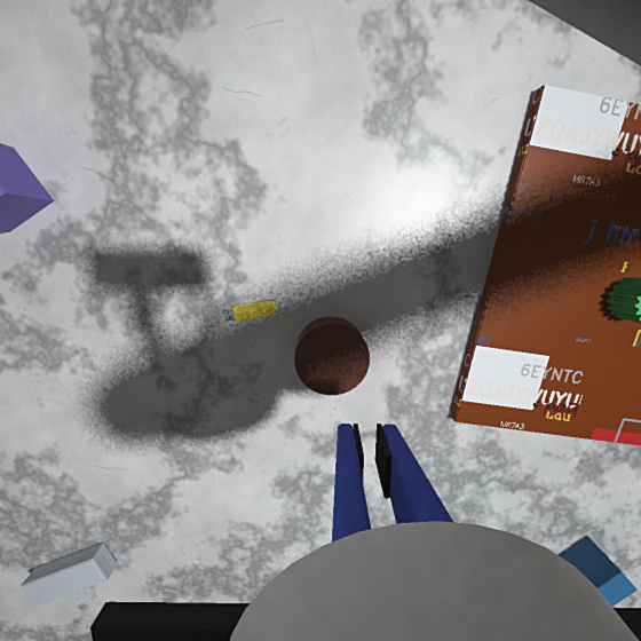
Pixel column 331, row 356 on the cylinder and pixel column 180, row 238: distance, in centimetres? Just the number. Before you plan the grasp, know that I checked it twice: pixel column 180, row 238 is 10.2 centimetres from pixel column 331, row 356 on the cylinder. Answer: 10.2
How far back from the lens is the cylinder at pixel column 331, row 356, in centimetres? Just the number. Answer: 18.3
